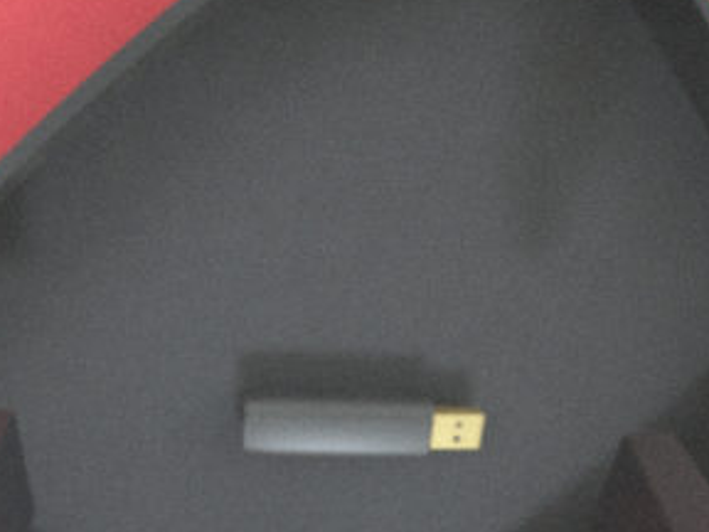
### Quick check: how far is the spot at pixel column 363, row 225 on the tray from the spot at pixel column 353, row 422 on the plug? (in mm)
42 mm

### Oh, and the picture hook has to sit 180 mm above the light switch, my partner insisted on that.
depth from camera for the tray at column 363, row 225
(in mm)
162 mm

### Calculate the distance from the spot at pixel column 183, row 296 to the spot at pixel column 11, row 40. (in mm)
66 mm

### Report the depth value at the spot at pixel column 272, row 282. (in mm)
161 mm

